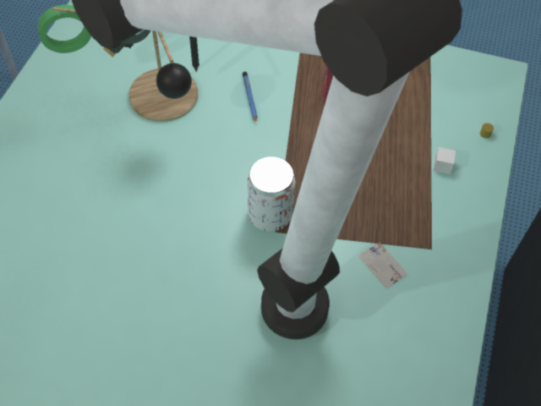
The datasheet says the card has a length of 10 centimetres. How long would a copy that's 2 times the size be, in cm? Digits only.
20
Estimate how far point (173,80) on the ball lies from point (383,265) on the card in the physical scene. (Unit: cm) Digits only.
63
